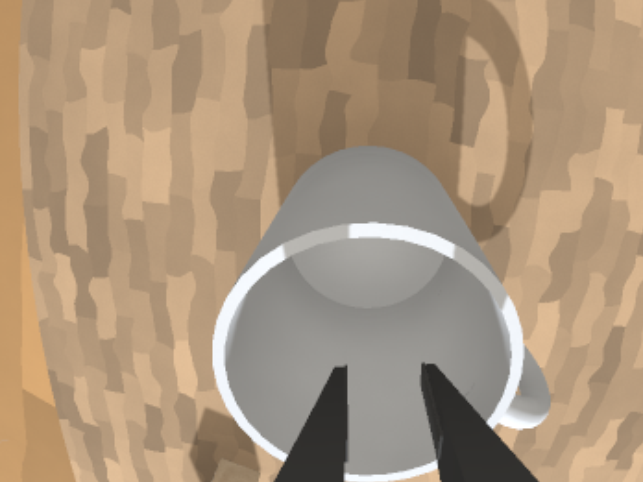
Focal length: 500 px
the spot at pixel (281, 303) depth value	177 millimetres
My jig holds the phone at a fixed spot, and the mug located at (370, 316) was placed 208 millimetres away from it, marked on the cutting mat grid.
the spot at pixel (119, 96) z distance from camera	198 millimetres
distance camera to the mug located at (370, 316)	208 millimetres
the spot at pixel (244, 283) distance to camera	107 millimetres
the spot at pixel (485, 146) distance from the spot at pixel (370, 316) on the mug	84 millimetres
